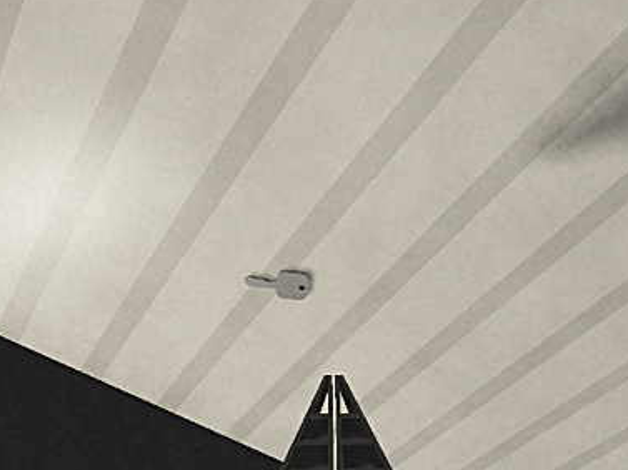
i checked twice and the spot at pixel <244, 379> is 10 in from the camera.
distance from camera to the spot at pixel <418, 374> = 9.6 in.
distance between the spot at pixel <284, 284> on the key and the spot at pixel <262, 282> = 0.5 in.
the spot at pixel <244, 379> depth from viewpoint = 10 in.
